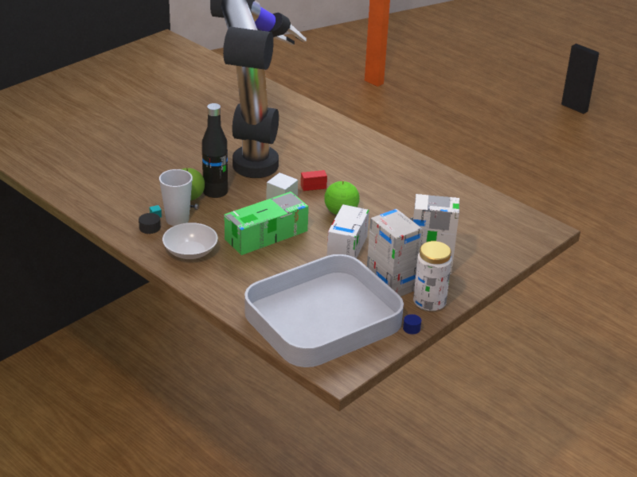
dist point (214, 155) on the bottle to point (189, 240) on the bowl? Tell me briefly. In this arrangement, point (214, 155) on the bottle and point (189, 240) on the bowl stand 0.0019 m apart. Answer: About 0.2 m, going by the photo. Is 0.0019 m a typo?
